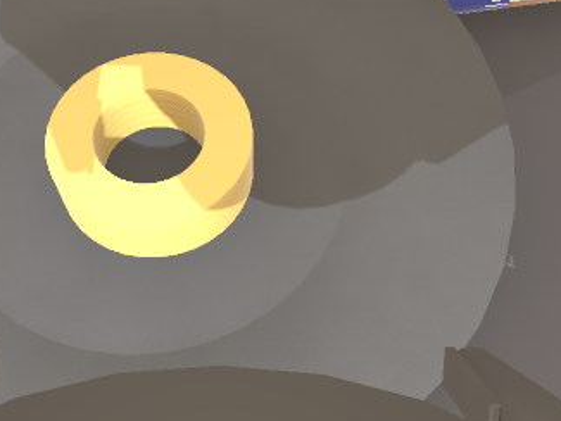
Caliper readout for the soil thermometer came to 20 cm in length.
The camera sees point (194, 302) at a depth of 22.2 cm.
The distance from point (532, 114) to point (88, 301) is 15 cm.
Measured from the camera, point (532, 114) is 25.9 cm away.
